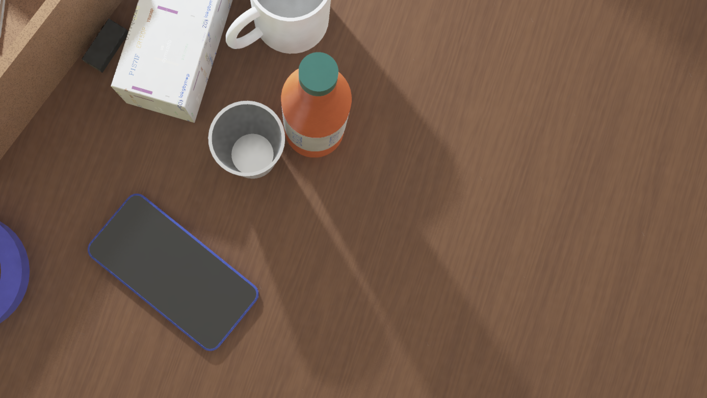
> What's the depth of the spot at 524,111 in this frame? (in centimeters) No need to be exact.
91 cm.
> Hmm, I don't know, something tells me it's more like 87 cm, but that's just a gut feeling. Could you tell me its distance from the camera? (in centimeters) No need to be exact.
91 cm.
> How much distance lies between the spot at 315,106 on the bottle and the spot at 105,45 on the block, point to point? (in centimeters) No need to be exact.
28 cm.
